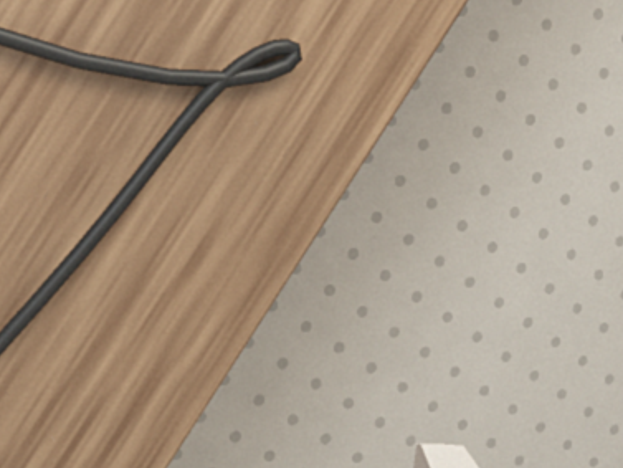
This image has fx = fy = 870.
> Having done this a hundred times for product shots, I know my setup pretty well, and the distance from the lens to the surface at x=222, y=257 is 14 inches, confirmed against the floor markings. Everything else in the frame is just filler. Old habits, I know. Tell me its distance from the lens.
14 inches
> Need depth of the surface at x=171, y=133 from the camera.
13.1 inches
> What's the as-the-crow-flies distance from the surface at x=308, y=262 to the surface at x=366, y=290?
3.4 inches
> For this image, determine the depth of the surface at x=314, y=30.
13.9 inches
